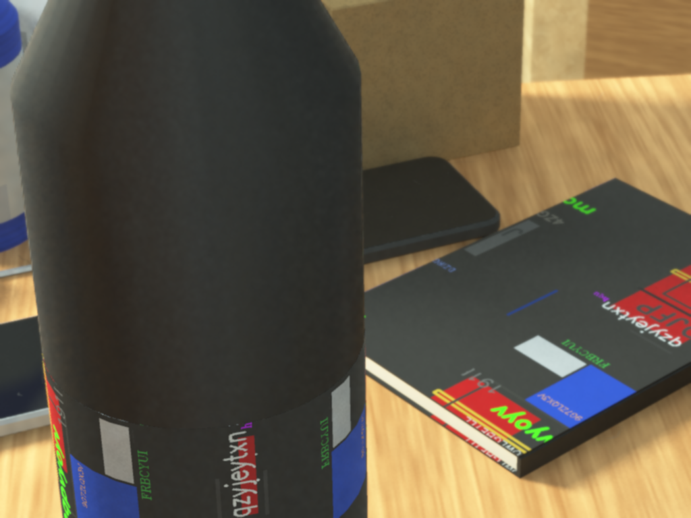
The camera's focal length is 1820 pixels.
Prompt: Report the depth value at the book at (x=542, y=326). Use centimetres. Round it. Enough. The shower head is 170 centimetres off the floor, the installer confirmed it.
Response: I'd estimate 76 centimetres.

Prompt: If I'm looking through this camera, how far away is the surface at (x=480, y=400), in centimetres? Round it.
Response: 72 centimetres, roughly.

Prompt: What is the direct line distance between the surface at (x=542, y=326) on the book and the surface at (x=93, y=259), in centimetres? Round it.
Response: 35 centimetres

